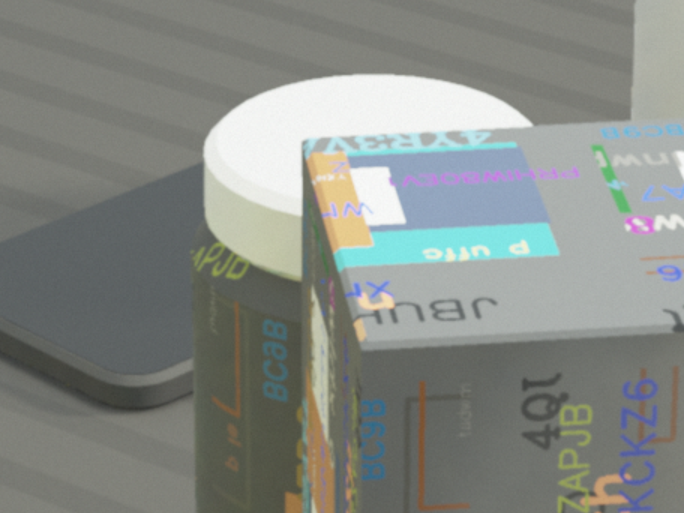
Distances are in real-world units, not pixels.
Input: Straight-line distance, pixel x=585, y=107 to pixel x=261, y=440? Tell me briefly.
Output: About 12.9 inches.
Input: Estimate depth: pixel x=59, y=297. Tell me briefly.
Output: 35.1 inches or so.
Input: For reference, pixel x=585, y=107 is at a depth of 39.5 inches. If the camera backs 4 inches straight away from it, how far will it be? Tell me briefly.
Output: It works out to 43.5 inches.
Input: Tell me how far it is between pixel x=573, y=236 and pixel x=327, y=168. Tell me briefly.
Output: It comes to 1.5 inches.
